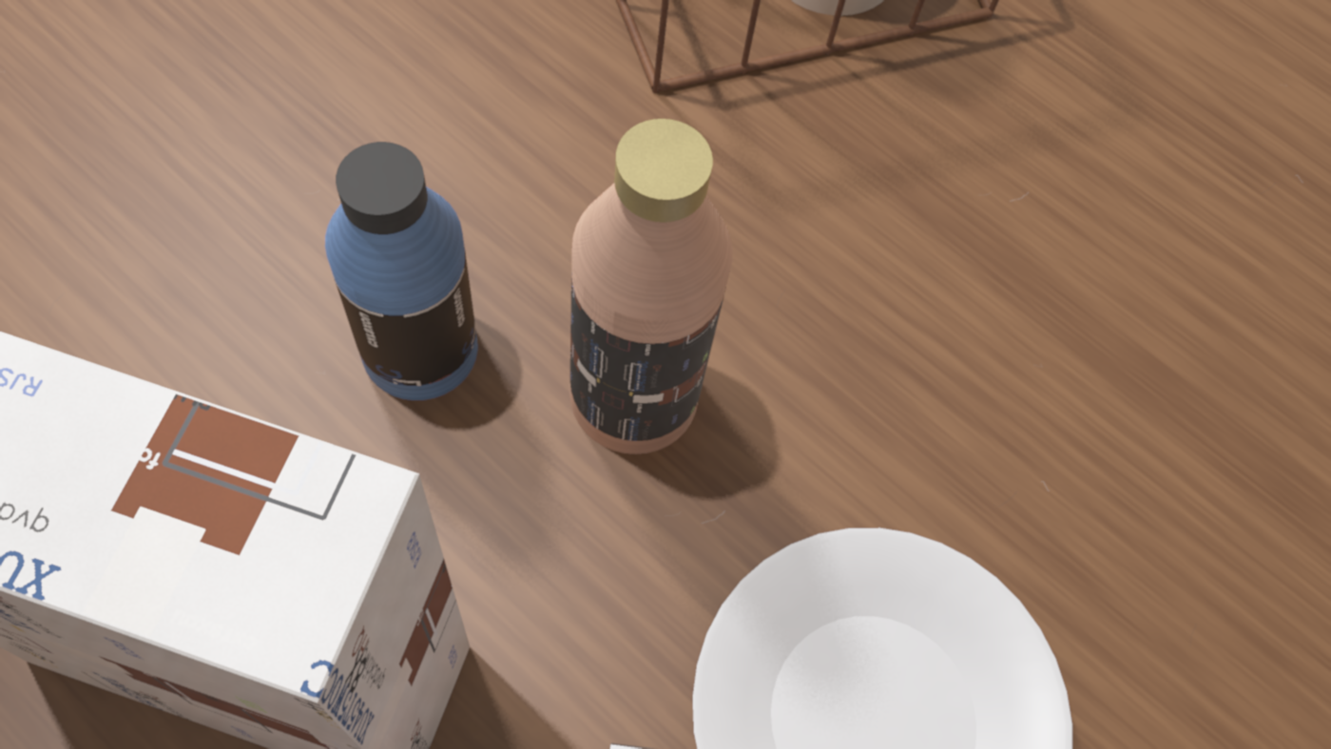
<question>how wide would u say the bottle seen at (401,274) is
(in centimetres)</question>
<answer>Around 4.8 centimeters</answer>
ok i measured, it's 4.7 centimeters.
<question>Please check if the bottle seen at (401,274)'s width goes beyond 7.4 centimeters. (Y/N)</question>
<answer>N</answer>
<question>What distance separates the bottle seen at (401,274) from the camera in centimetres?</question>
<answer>Around 43.5 centimeters</answer>
